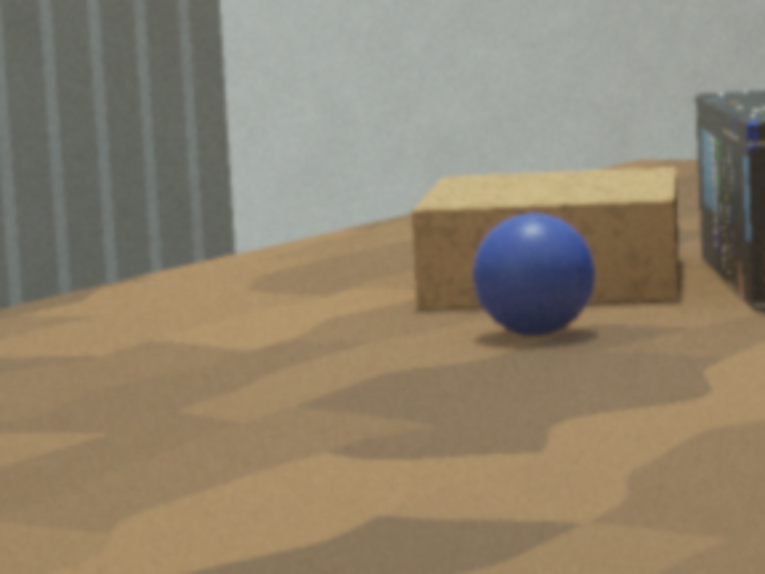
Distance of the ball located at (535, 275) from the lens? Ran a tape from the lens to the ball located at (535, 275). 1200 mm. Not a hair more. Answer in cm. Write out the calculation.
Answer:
Distance from the camera ≈ 120.0 cm (from the question)
There's nothing to calculate: the depth is 120.0 cm.
